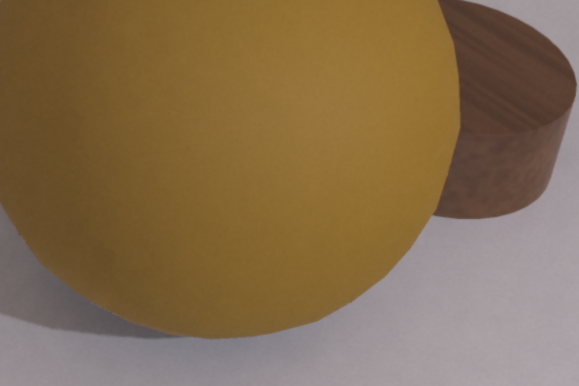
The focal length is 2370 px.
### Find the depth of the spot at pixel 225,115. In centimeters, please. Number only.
36.5

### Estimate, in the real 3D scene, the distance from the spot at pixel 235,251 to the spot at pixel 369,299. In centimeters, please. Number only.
6.3

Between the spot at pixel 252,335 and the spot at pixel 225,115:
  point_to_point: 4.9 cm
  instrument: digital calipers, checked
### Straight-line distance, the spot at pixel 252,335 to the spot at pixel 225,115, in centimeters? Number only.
4.9

